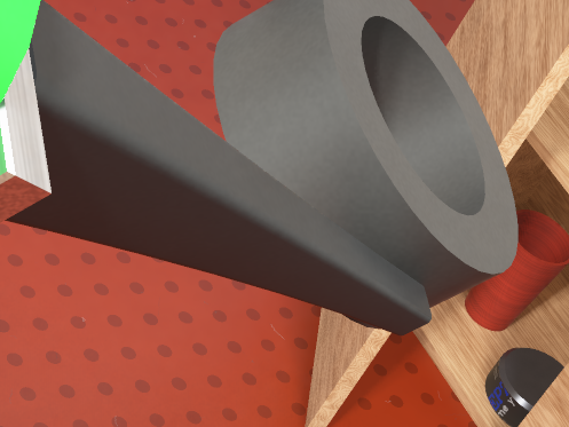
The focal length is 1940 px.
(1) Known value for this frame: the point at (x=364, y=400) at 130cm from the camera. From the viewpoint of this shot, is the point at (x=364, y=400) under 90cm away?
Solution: nope
